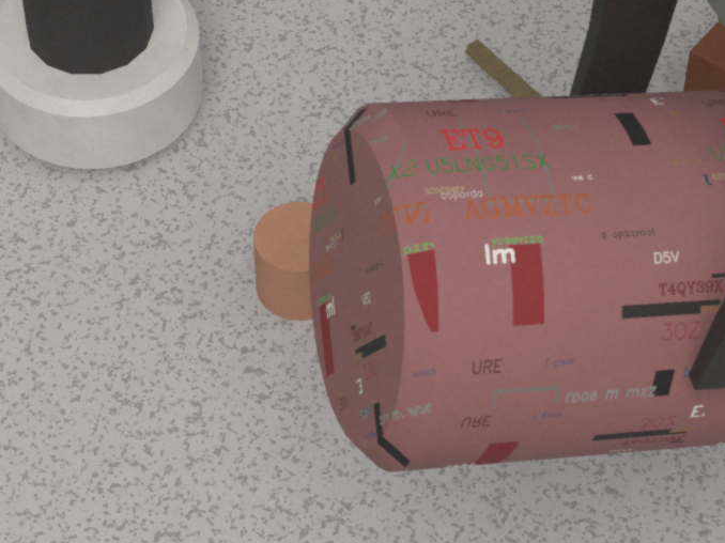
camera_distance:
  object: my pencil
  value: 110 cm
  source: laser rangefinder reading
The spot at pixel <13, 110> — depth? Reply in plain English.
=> Along the camera's viewing axis, the spot at pixel <13, 110> is 81.3 cm out.
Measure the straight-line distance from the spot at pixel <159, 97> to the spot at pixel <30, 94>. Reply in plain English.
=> The segment joining the spot at pixel <159, 97> and the spot at pixel <30, 94> has a length of 4.4 cm.
